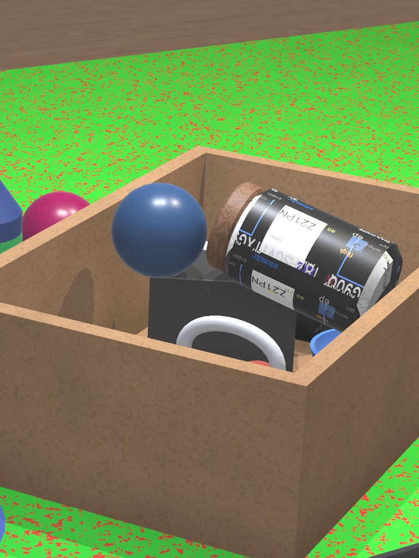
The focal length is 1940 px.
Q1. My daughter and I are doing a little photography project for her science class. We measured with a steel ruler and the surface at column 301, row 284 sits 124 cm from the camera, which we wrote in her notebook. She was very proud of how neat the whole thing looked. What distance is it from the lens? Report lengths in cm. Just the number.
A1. 124

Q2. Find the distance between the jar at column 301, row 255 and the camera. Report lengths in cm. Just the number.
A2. 124

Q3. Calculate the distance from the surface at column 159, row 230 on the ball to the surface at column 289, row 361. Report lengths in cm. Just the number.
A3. 14

